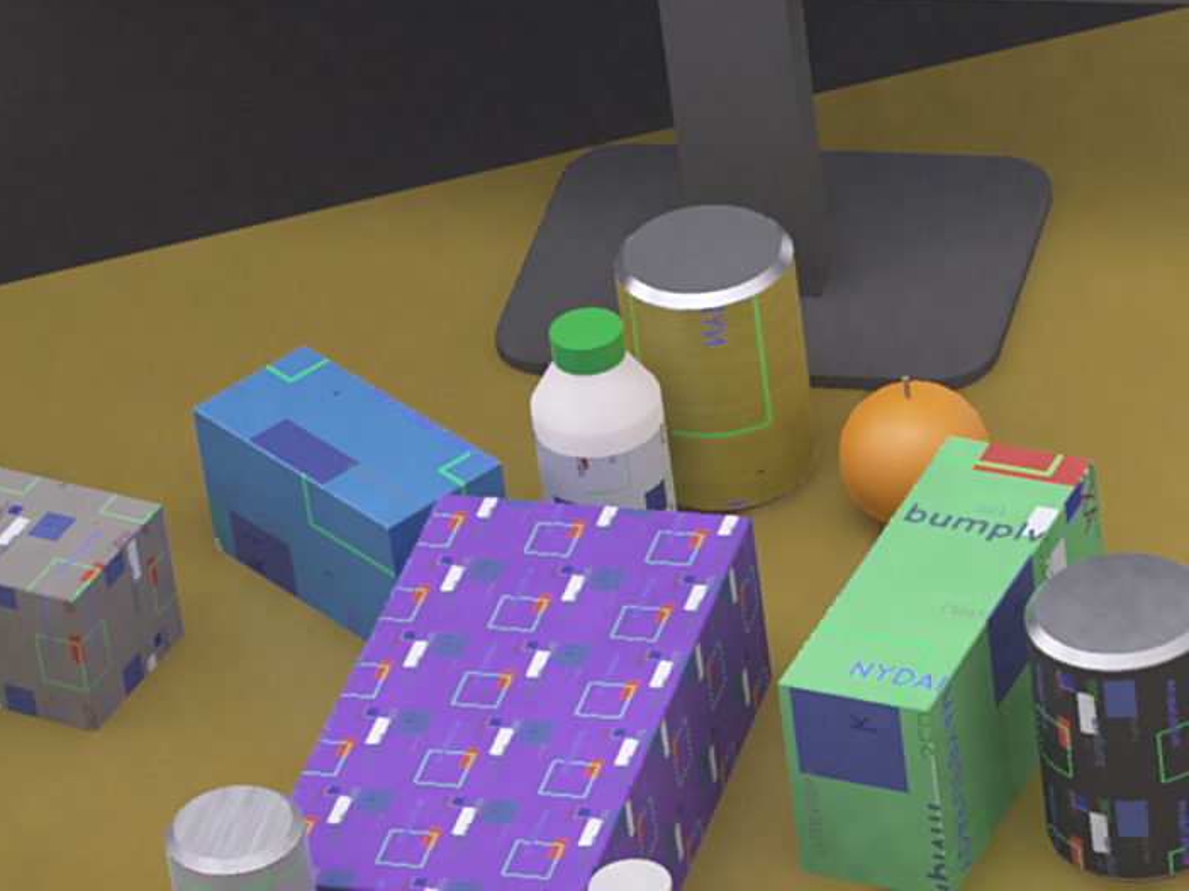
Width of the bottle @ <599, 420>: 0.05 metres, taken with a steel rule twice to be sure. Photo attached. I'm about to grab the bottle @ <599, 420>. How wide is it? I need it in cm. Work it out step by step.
Actual span = 5.0 cm, as given
So the width is 5.0 cm.
